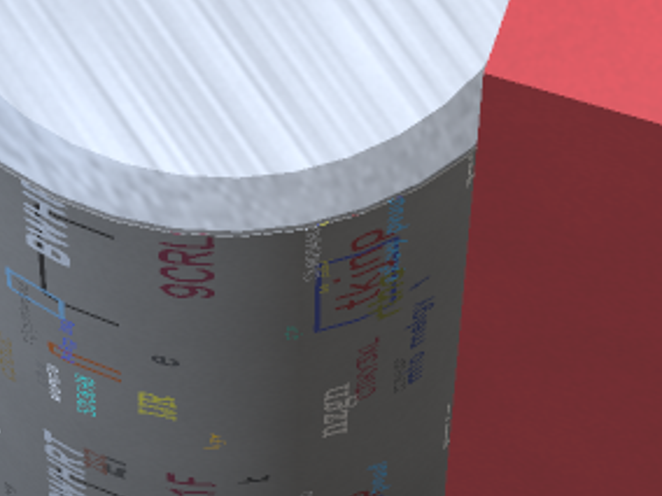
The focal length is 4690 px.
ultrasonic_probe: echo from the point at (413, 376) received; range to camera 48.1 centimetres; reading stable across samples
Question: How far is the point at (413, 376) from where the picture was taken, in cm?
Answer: That's 48.1 centimeters.

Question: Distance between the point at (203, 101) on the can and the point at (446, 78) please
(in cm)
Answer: 2.3 centimeters

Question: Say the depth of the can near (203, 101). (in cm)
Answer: 44.2 centimeters from the camera.

